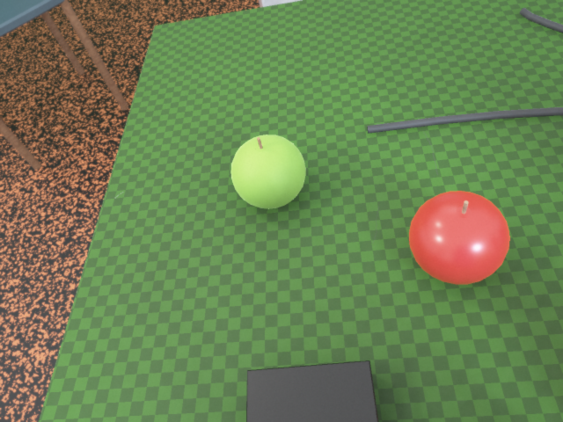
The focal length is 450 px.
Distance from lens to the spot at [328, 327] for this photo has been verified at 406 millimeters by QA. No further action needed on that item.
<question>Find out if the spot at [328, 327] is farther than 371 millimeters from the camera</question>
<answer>Yes</answer>
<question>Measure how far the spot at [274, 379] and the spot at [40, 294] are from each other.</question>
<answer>1615 millimeters</answer>
